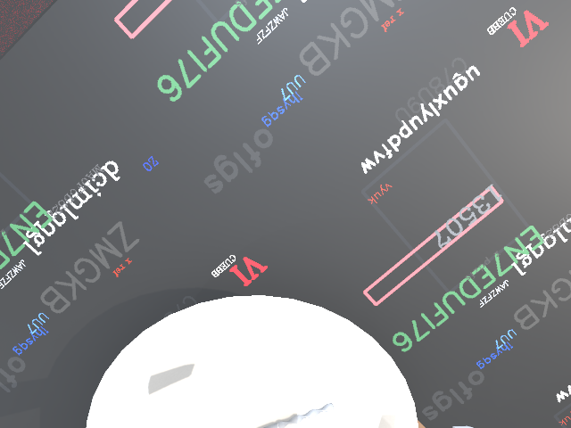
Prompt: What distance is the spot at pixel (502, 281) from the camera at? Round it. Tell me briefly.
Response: The range from the camera to the spot at pixel (502, 281) is 0.19 m.

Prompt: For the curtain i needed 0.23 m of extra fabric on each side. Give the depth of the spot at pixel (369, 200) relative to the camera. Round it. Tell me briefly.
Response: The spot at pixel (369, 200) sits 0.18 m from the camera.

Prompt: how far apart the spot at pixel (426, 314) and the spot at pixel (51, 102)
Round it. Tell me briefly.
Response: From the spot at pixel (426, 314) to the spot at pixel (51, 102) it is 0.19 m.

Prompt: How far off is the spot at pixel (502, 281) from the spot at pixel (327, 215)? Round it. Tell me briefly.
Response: Going straight from the spot at pixel (327, 215) to the spot at pixel (502, 281) covers 0.09 m.

